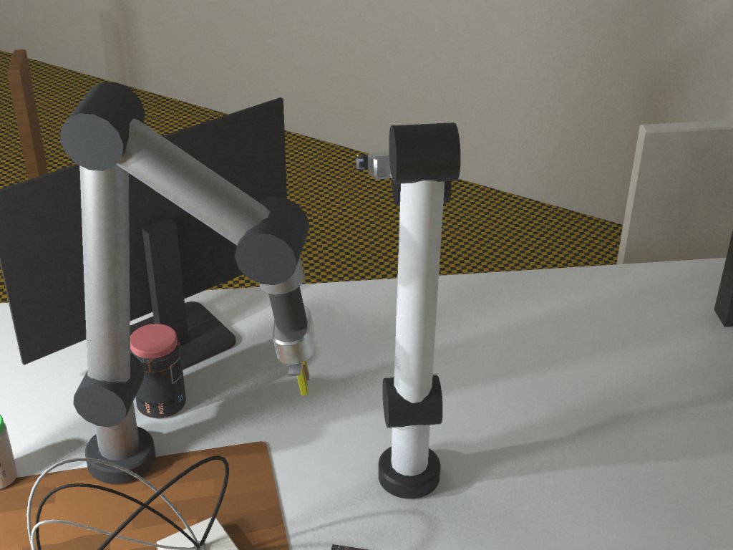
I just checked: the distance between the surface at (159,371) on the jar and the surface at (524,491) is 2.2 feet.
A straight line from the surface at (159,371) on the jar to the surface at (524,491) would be 2.2 feet long.
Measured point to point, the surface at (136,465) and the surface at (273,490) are 0.8 feet apart.
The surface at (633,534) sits 6.1 feet from the camera.
